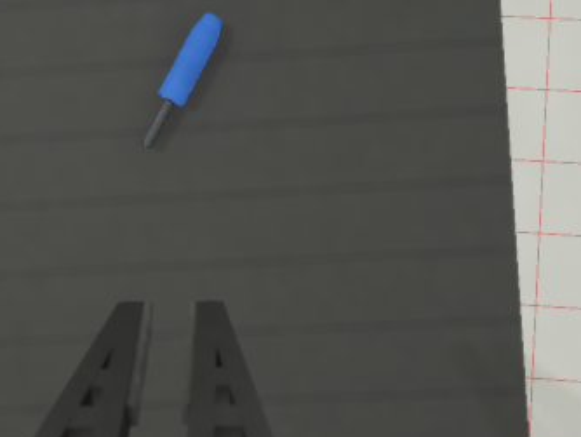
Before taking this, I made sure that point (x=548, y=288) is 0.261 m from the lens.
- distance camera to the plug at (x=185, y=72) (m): 0.241
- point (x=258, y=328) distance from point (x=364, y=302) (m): 0.043
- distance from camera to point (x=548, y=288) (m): 0.261
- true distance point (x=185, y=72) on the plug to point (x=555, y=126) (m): 0.145
